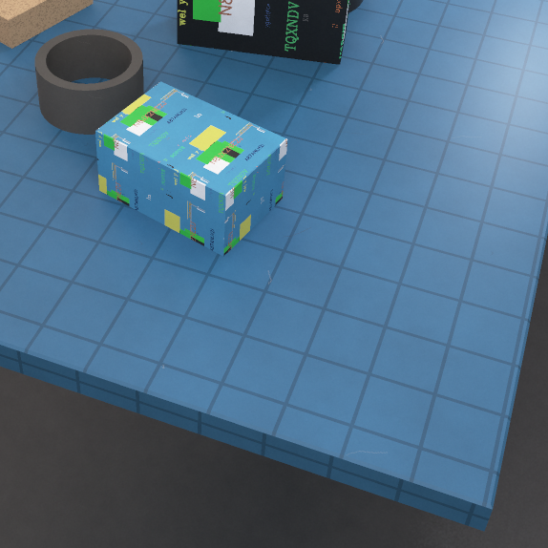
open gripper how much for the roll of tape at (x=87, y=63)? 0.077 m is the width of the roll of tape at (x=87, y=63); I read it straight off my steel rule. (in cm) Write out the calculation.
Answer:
True size = 7.7 cm (your figure)
So the width is 7.7 cm.
